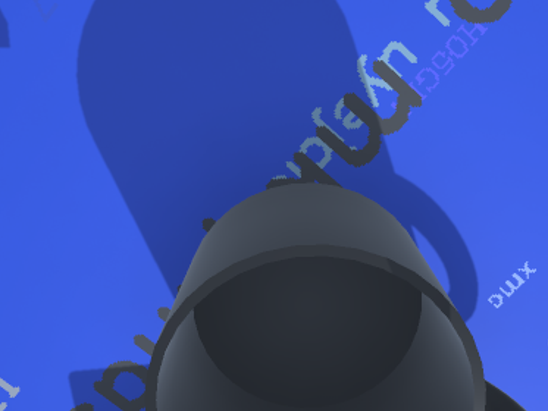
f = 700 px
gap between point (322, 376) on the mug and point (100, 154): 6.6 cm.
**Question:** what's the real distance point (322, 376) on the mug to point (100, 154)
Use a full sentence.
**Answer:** Measured in 3D, the distance from point (322, 376) on the mug to point (100, 154) is 6.6 cm.

